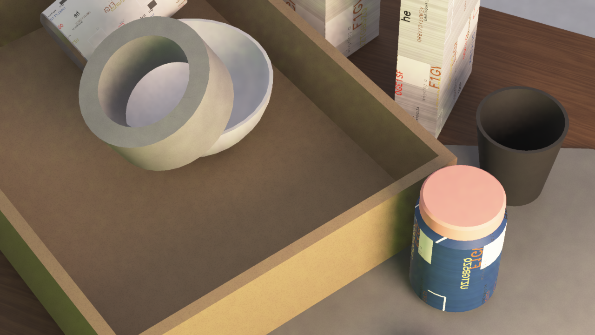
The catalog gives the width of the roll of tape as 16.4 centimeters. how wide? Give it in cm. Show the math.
Actual span ≈ 16.4 cm (as stated)
Answer: 16.4 cm
